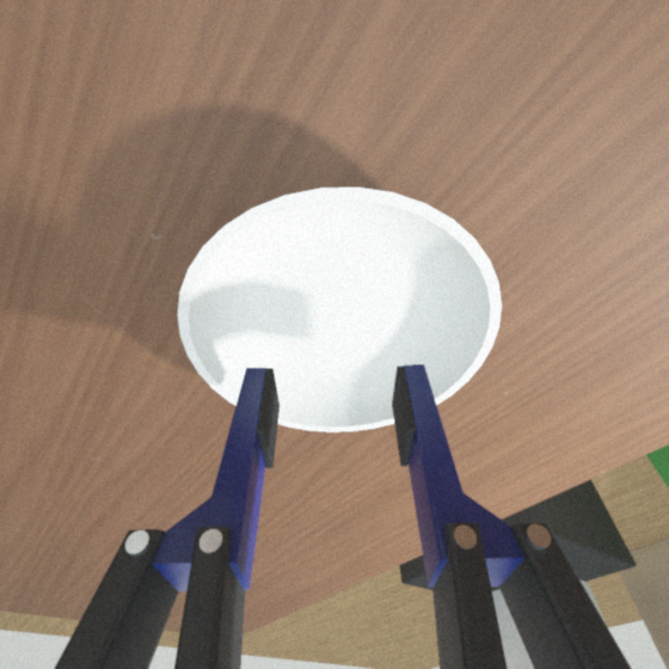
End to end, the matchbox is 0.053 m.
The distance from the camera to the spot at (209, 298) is 0.12 m.
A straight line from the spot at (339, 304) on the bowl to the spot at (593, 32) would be 0.09 m long.
